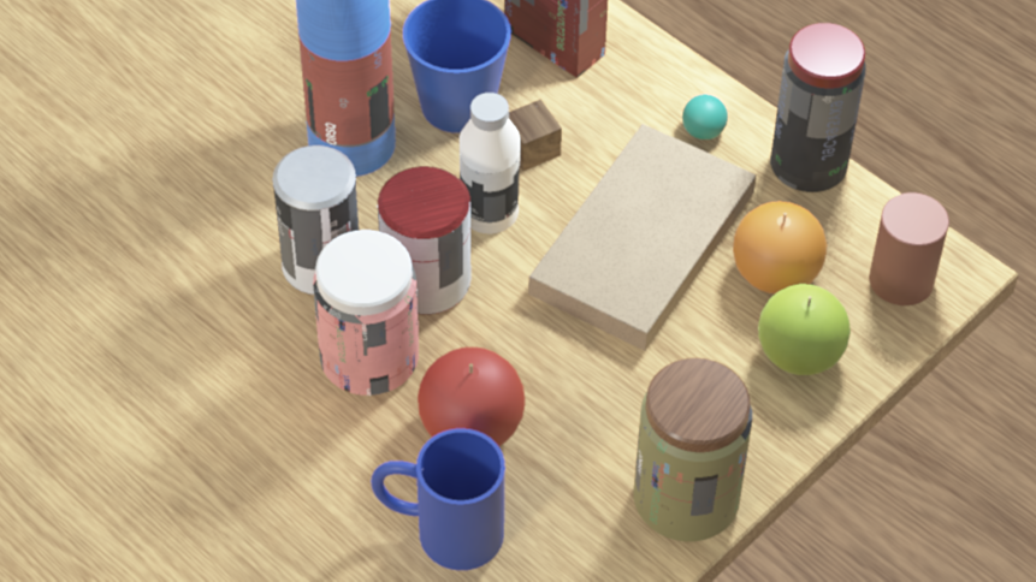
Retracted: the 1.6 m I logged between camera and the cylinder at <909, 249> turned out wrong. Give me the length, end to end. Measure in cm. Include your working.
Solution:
Distance from the camera ≈ 193.2 cm
Edge pixels: (896, 304), (920, 194)
Size in pixels = √((920 - 896)² + (304 - 194)²) = 113 px
Focal length ≈ 2380 px
True size = distance from the camera × size in pixels / focal length = 193.2 × 113 / 2380 = 9.2 cm
